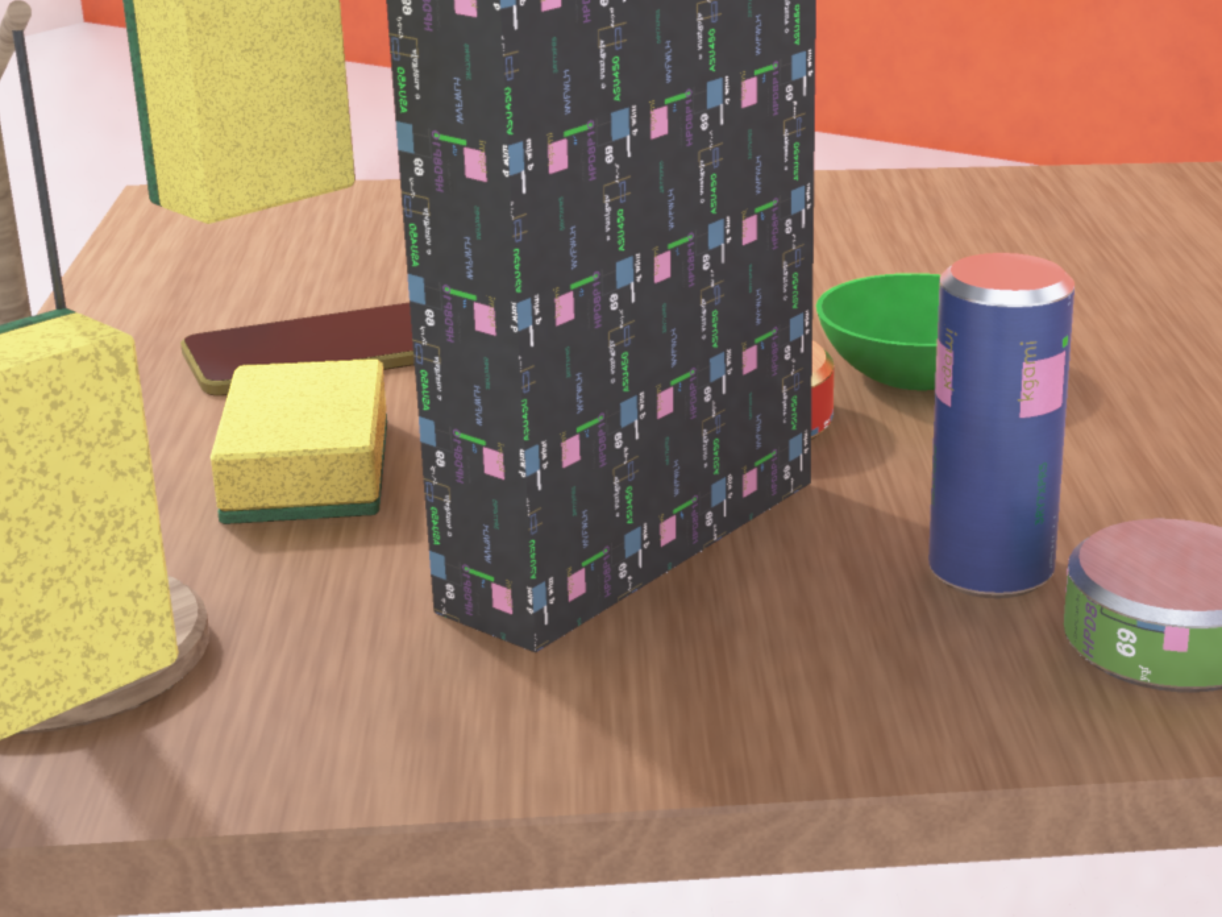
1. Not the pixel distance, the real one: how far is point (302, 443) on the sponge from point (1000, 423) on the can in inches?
about 12.2in
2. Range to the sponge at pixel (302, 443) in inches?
about 33.7in
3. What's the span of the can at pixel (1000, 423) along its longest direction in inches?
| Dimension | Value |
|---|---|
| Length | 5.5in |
5.5in
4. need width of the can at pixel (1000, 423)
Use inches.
about 2in
